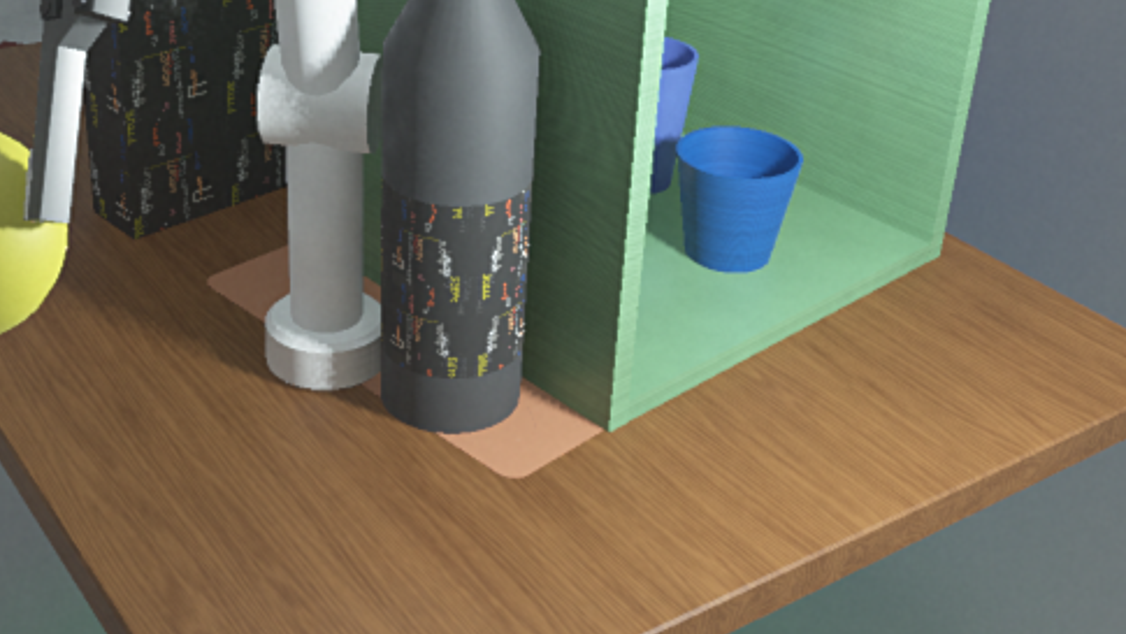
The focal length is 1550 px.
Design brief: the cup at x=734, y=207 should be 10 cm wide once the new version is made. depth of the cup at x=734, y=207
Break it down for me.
Physical size ≈ 7.3 cm
Opposite edges: (682, 182), (783, 216)
Size in the image = sqrt((783 - 682)^2 + (216 - 182)^2) = 107 px
Depth = focal length * physical size / size in the image = 1550 * 7.3 / 107 = 105.7 cm
